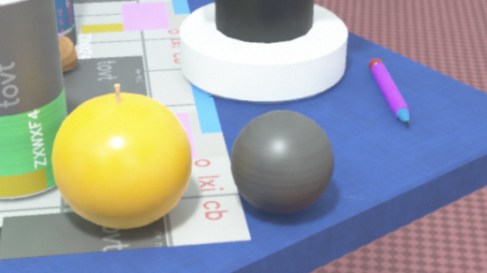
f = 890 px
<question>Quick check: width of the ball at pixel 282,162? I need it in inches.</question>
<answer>Something like 2.2 inches.</answer>
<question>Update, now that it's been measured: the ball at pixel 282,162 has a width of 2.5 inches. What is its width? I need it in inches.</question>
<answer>2.5 inches, as you mentioned.</answer>
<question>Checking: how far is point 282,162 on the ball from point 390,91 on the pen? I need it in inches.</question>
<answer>It comes to 8 inches.</answer>
